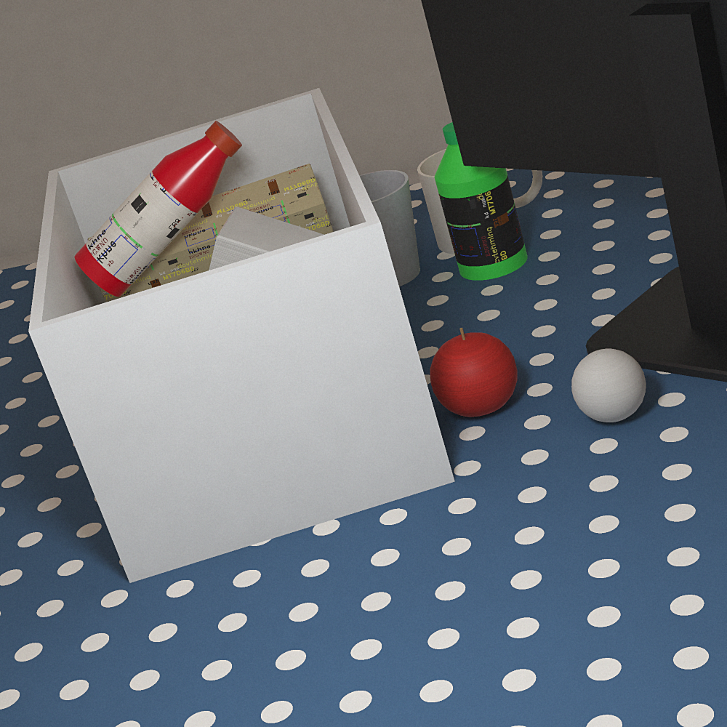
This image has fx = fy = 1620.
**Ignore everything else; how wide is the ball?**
About 0.06 m

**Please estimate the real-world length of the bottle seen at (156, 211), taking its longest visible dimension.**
About 0.17 m

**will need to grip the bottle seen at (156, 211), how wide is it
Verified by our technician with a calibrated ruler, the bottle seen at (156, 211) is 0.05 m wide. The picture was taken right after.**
0.05 m

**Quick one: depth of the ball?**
About 1.21 m

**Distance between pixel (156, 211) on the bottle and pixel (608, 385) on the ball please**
About 0.4 m

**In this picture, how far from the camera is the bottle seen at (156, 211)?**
About 1.33 m

